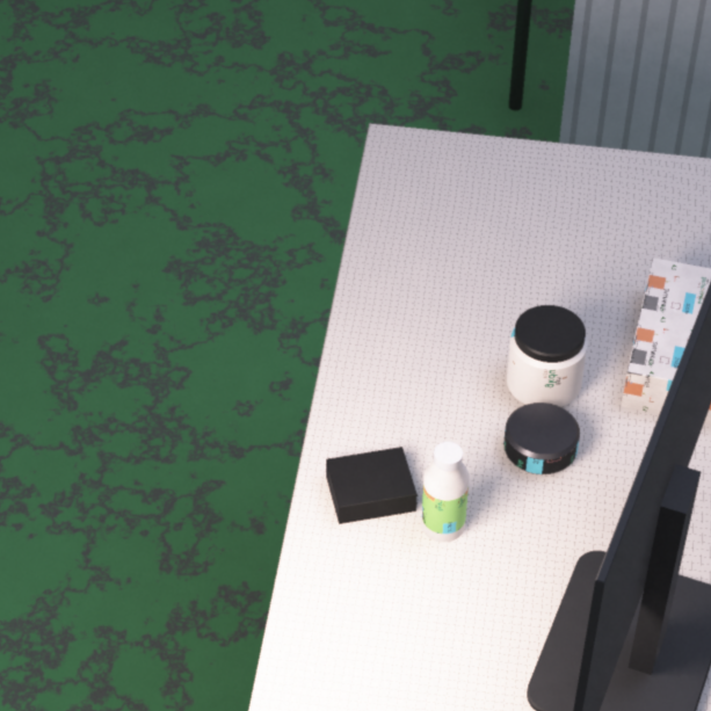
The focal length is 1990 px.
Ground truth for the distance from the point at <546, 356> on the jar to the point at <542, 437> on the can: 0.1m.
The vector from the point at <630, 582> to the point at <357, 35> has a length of 2.8m.
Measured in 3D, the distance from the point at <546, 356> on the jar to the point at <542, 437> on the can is 0.1m.
